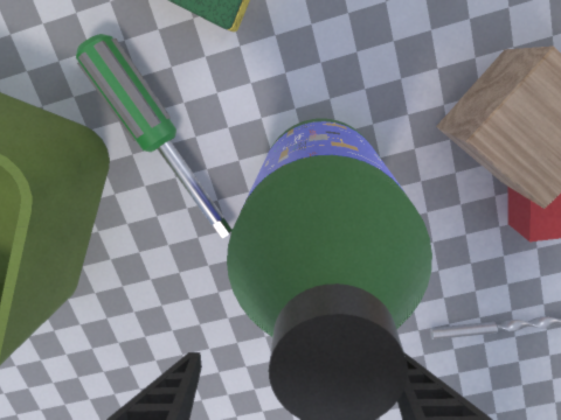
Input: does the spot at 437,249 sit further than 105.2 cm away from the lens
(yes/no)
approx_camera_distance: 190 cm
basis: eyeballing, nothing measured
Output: no
